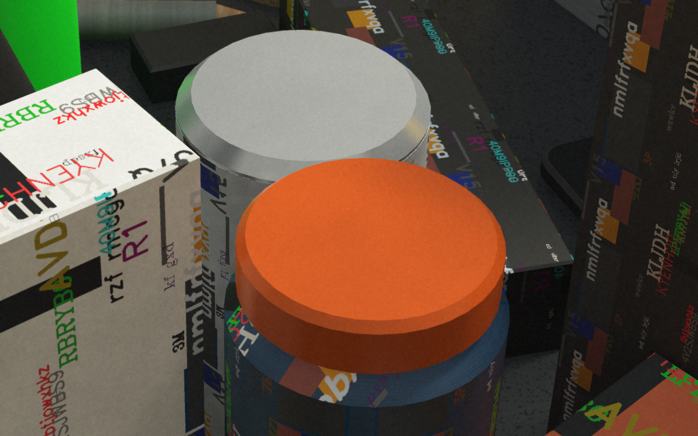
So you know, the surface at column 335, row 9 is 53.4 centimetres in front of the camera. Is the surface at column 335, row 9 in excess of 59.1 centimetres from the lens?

Nope

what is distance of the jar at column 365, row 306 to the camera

Approximately 29.7 centimetres

